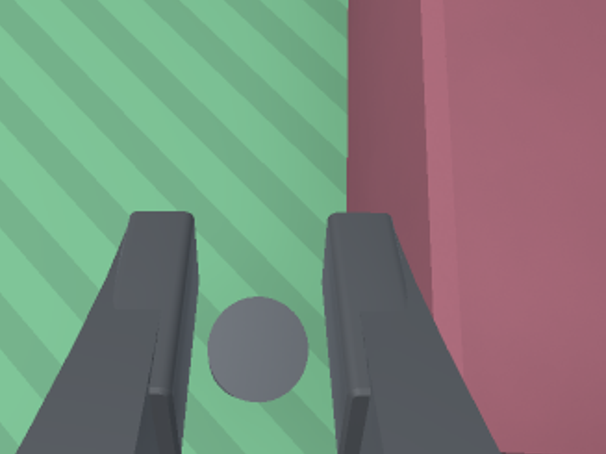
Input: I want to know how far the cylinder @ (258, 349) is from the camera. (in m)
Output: Maybe 0.15 m.
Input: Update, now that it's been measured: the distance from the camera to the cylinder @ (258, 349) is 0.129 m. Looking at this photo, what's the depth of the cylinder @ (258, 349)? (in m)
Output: From what you told me, 0.129 m.
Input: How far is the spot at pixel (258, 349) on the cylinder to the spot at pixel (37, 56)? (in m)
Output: It comes to 0.112 m.
